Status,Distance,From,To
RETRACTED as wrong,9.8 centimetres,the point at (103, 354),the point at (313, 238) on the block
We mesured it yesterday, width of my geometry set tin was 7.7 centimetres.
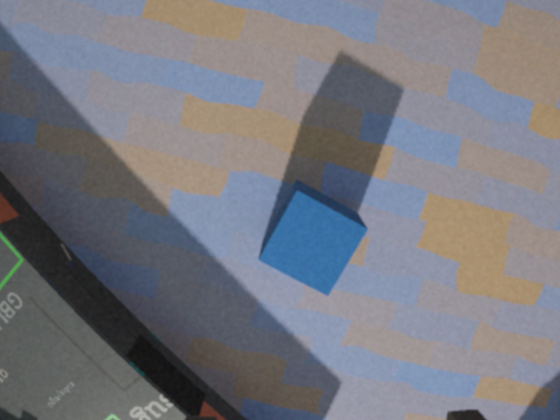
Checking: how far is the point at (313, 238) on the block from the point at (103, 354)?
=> 9.3 centimetres
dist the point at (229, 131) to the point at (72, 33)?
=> 7.9 centimetres
